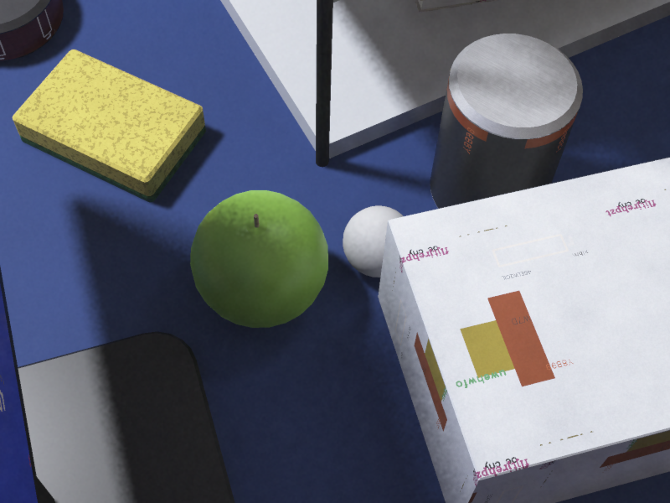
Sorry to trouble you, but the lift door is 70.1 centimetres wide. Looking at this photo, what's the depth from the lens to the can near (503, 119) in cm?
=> 53.4 centimetres.
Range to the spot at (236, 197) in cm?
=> 56 centimetres.
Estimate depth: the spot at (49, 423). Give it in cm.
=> 54.9 centimetres.
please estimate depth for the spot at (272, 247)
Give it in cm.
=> 53.7 centimetres.
